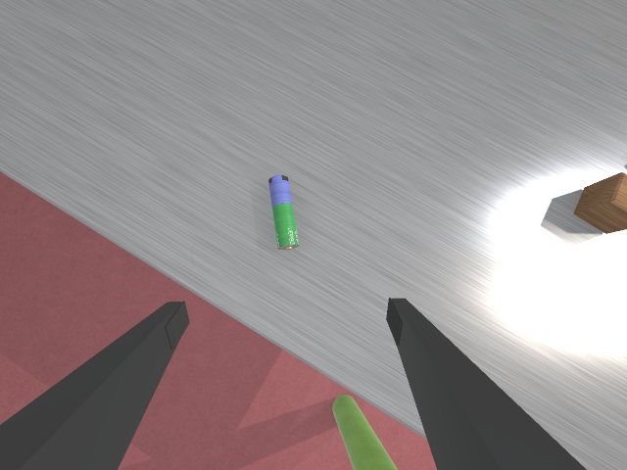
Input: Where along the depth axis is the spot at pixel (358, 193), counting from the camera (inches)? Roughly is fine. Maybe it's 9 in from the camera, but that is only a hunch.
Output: 8 in.
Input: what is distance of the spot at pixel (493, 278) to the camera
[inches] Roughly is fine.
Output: 8 in.
